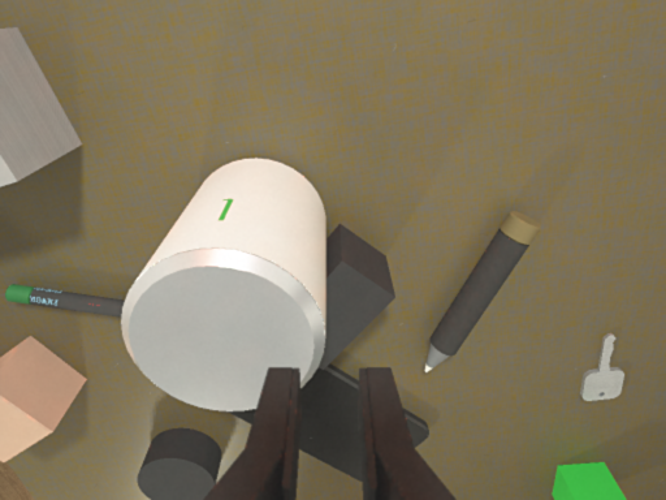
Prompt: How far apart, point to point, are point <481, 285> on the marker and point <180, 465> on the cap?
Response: 23.8 centimeters

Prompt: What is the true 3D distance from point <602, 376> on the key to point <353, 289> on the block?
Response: 20.5 centimeters

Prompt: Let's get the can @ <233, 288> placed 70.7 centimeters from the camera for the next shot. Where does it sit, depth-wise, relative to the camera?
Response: 15.6 centimeters

